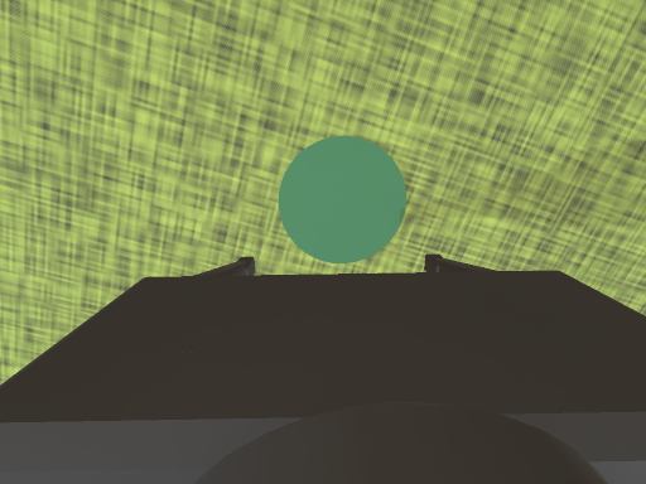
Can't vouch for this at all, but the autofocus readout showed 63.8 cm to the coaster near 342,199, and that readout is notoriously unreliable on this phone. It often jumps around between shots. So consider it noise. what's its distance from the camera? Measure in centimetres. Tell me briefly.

About 22.2 centimetres.

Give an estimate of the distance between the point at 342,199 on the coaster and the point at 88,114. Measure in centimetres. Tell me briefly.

19.2 centimetres or so.

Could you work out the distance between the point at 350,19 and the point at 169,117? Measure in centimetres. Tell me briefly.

The distance is about 14.2 centimetres.

